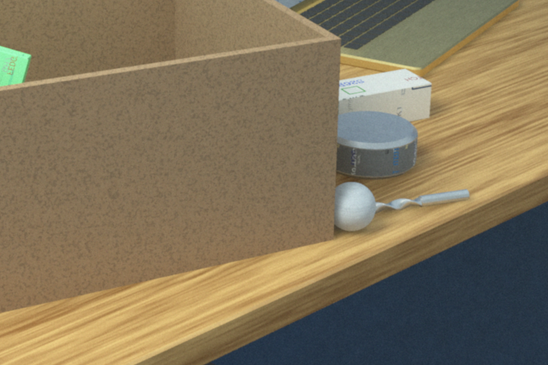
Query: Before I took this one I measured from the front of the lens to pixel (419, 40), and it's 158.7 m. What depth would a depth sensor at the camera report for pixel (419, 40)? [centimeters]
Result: About 158.7 centimeters, going by the photo. Is 158.7 m a typo?
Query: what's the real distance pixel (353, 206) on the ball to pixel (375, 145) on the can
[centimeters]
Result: 11.8 centimeters
